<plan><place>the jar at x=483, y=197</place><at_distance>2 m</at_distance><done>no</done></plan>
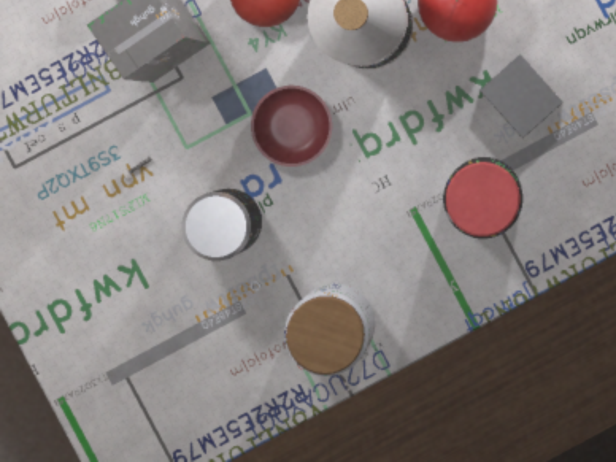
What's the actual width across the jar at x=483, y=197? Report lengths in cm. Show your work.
Depth ≈ 242.1 cm
Edges: (443, 197), (521, 197)
Span in pixels = 521 - 443 = 78 px
Focal length ≈ 2570 px
Actual span = depth · span in pixels / focal length = 242.1 · 78 / 2570 = 7.3 cm
